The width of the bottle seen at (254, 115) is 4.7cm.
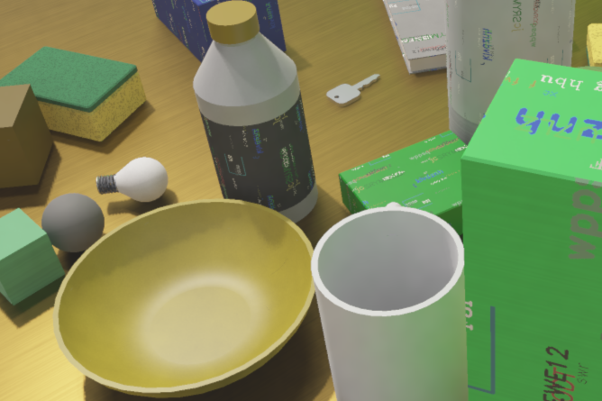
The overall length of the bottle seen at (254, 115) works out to 10.2cm.
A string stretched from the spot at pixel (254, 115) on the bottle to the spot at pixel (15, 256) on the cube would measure 12.9cm.
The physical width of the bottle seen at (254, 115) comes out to 4.7cm.
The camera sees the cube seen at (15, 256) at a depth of 41.5cm.
